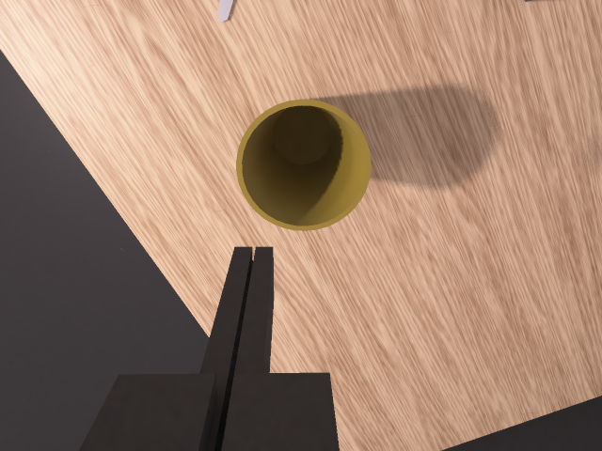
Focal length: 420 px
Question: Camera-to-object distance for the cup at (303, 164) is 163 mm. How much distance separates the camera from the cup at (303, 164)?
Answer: 163 mm

